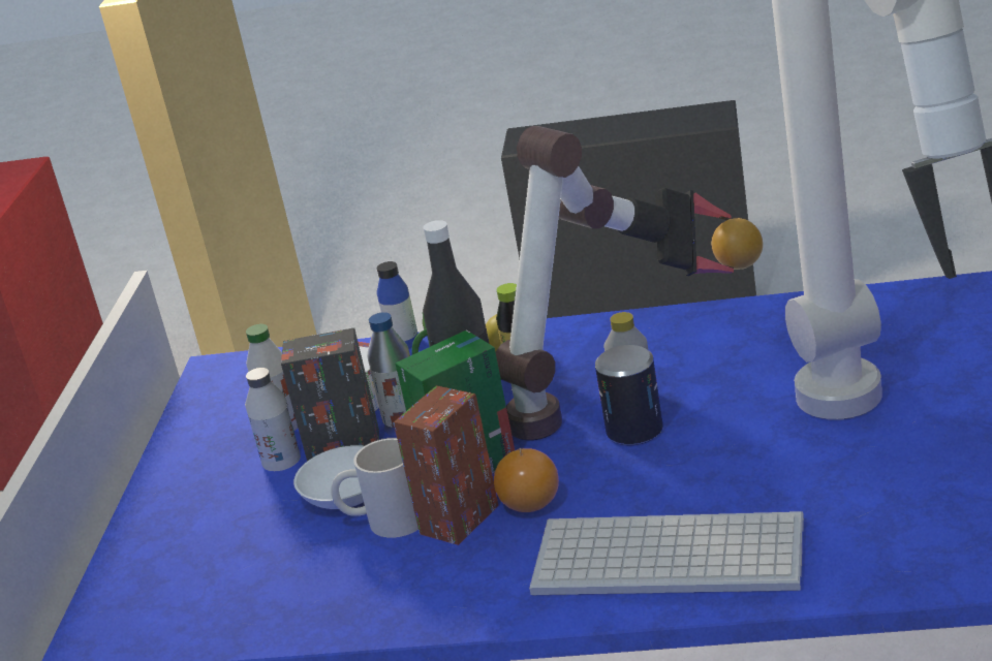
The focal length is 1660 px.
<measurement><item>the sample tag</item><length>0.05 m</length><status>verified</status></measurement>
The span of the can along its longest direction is 0.13 m.
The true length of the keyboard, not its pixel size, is 0.3 m.
